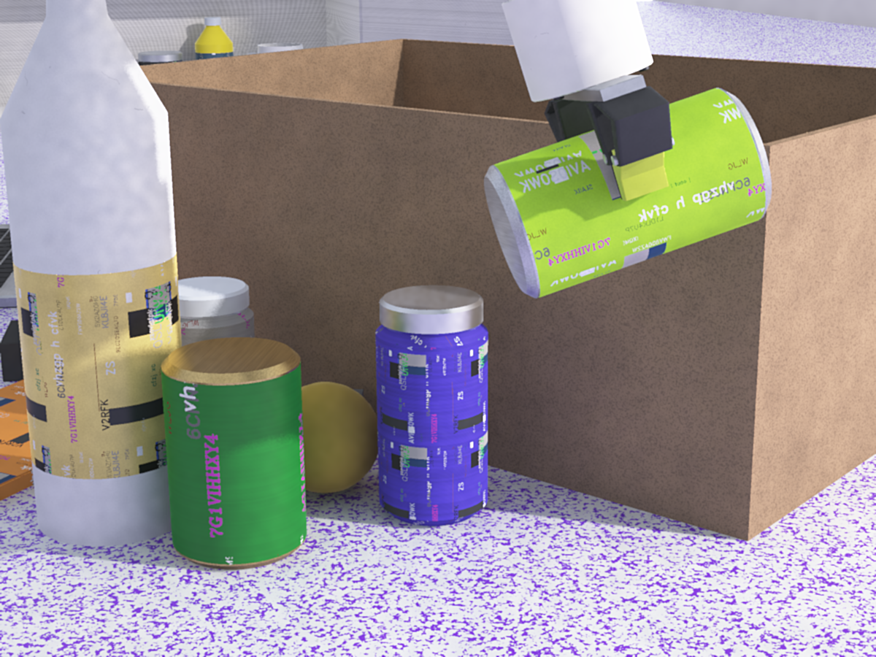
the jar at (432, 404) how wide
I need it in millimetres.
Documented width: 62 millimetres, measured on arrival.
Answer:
62 millimetres wide.
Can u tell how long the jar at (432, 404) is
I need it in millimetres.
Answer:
It's 137 millimetres long.
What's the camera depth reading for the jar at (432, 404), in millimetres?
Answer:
Depth: 788 millimetres.
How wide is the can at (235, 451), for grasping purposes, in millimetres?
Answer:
73 millimetres wide.
